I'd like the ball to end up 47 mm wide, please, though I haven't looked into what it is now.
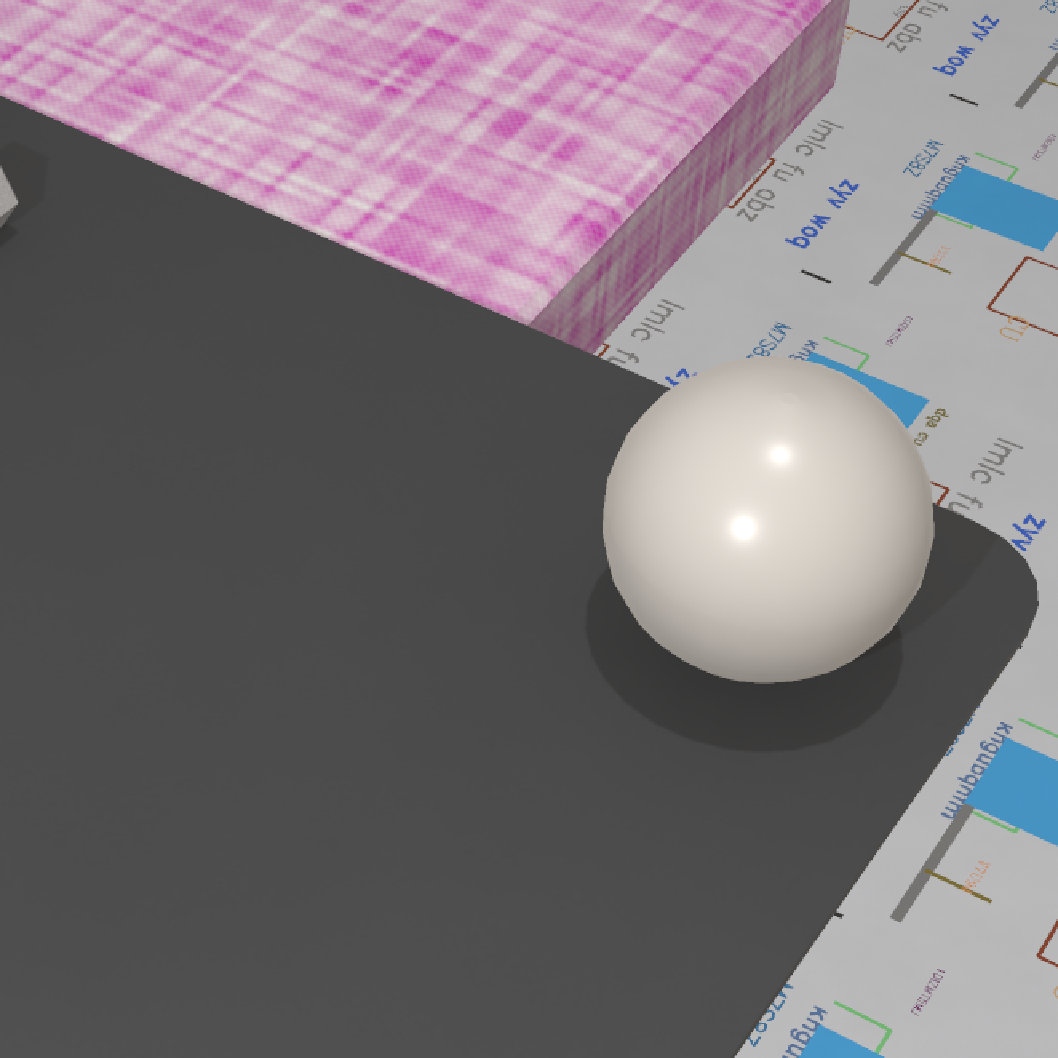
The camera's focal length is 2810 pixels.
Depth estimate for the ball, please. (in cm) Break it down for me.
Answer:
Real size ≈ 4.2 cm
Endpoints: (631, 428), (904, 610)
Size in pixels = sqrt((904 - 631)^2 + (610 - 428)^2) = 328 px
Depth = focal length * real size / size in pixels = 2810 * 4.2 / 328 = 36.0 cm
